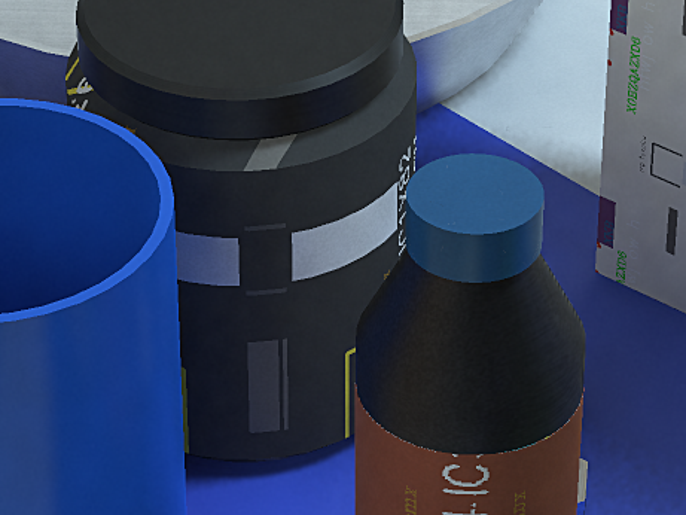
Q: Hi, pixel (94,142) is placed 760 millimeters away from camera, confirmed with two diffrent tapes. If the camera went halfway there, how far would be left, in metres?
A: 0.38 m
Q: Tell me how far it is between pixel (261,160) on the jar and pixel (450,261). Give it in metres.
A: 0.087 m
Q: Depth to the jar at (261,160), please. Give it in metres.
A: 0.762 m
